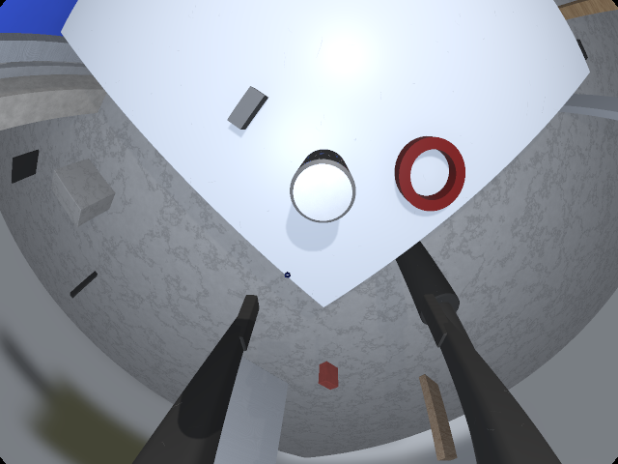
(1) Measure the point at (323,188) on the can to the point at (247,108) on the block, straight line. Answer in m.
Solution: Approx. 0.168m
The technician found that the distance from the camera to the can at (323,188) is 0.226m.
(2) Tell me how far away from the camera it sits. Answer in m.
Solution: 0.226m
